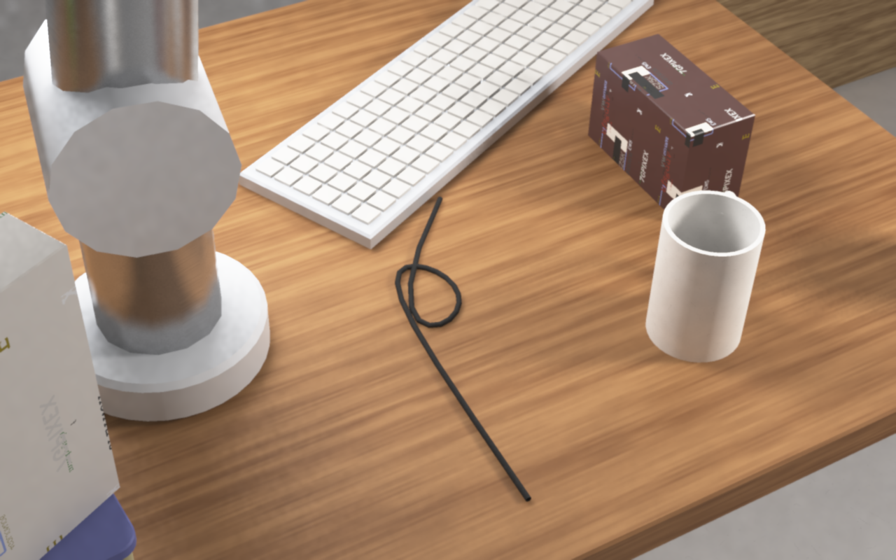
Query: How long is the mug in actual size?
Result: 0.118 meters
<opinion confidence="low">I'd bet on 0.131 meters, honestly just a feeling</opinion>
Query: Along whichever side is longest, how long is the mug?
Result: 0.118 meters
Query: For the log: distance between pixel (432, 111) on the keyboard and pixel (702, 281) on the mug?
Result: 0.325 meters
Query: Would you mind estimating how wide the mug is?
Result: 0.065 meters
